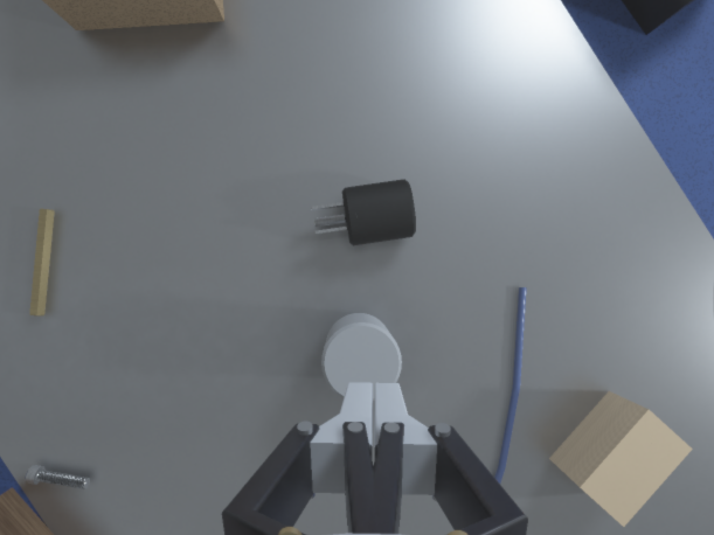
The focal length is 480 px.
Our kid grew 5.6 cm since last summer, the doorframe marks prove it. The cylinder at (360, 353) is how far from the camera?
22 cm.
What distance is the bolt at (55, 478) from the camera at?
26 cm.
